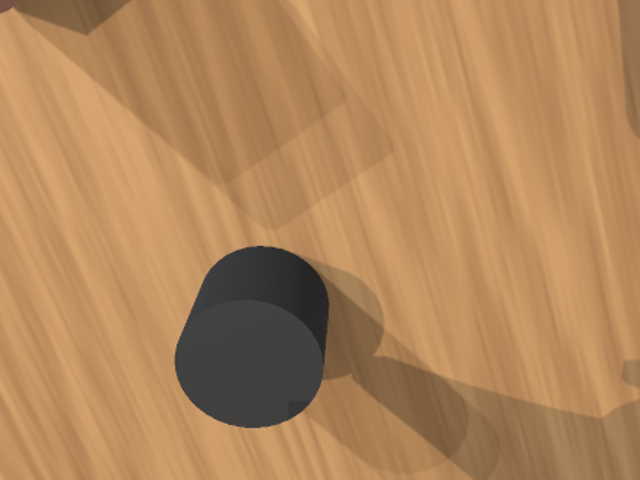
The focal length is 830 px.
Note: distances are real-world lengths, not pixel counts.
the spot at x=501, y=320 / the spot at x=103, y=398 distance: 8.2cm
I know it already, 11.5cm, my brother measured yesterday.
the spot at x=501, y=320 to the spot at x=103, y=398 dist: 11.5cm
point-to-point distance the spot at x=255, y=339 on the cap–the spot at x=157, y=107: 6.2cm
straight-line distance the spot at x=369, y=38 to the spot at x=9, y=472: 16.7cm
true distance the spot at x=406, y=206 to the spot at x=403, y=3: 5.1cm
